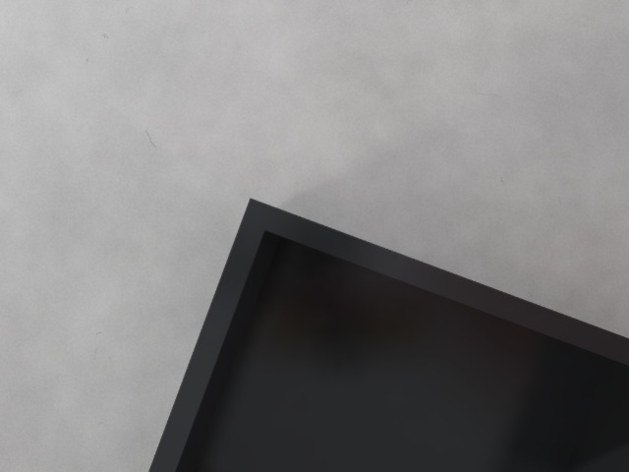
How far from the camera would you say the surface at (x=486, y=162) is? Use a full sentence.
The camera sees the surface at (x=486, y=162) at a depth of 0.187m.

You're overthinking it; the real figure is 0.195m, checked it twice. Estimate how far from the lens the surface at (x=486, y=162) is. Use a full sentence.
The z-distance from the camera to the surface at (x=486, y=162) is 0.195m.

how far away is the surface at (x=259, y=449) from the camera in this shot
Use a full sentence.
The distance between the lens and the surface at (x=259, y=449) is 0.193m.

